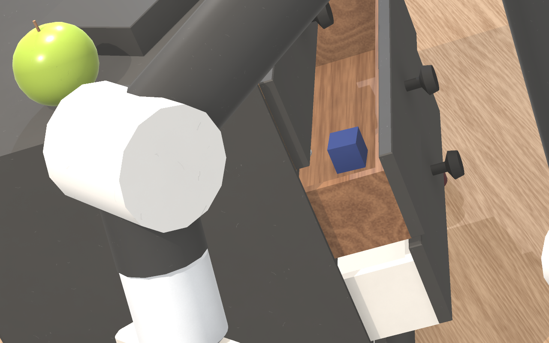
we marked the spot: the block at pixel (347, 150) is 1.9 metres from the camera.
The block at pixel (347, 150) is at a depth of 1.9 metres.
